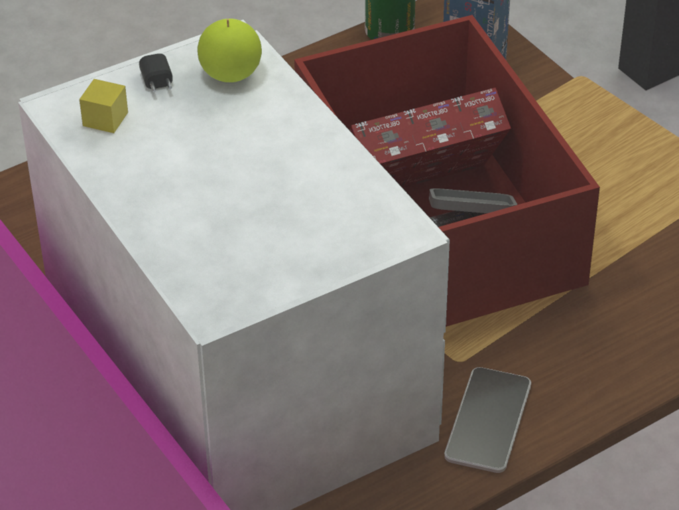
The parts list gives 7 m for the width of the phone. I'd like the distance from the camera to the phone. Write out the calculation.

7 m can't be right, so I'll go by the picture.
Real size ≈ 7.4 cm
Endpoints: (459, 410), (517, 428)
Apparent size = √((517 − 459)² + (428 − 410)²) = 61 px
Focal length ≈ 1920 px
Depth = focal length × real size / apparent size = 1920 × 7.4 / 61 = 232.9 cm
